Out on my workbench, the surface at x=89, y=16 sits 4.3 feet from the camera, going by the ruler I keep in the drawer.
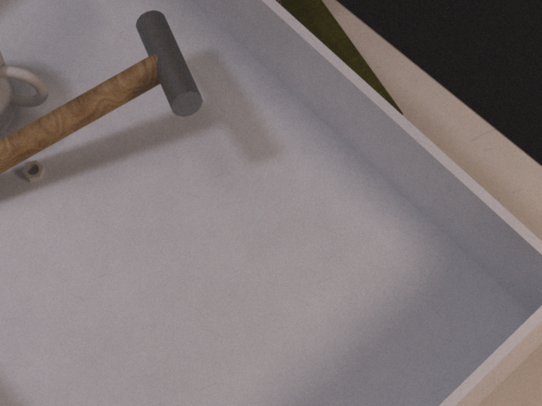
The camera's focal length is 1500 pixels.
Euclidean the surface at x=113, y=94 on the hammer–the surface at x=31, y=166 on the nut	0.3 feet
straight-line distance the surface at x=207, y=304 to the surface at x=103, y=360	0.3 feet
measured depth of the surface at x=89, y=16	4.3 feet
